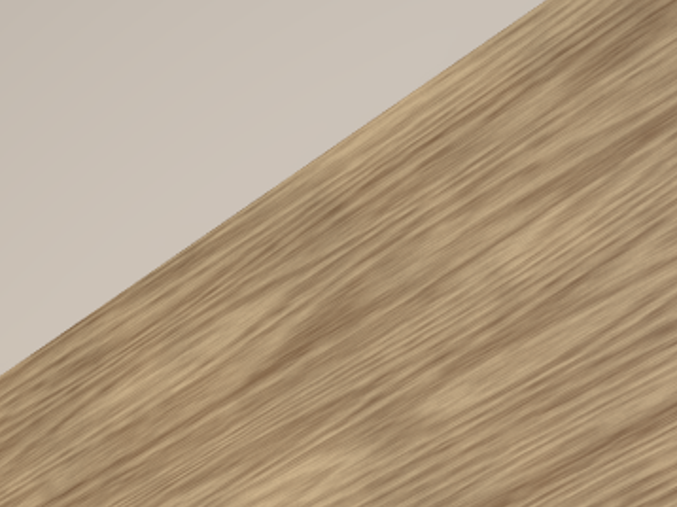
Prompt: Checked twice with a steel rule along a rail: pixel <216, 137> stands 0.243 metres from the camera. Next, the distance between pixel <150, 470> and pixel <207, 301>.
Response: 0.047 metres

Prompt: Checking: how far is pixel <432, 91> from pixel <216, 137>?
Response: 0.059 metres

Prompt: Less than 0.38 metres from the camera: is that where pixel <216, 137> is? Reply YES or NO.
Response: YES

